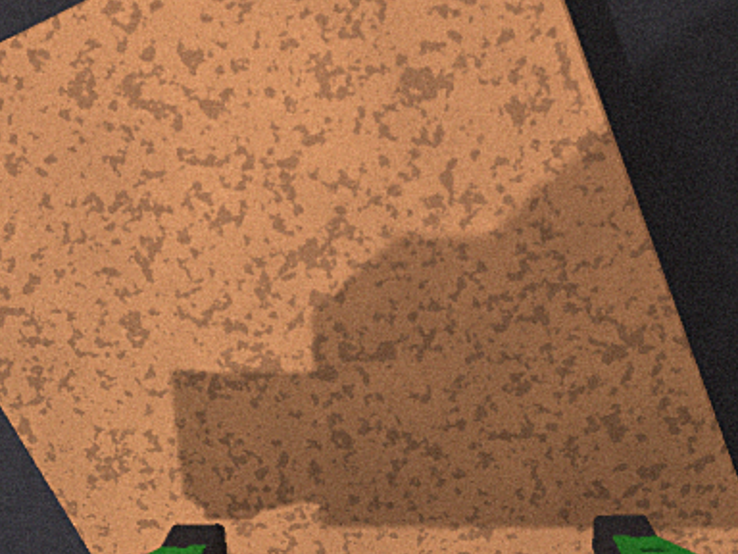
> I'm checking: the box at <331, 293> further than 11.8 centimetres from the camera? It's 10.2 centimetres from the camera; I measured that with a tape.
no
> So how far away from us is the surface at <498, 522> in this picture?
10.8 centimetres
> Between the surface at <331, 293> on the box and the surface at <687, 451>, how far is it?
5.7 centimetres
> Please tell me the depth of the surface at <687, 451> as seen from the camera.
10.3 centimetres
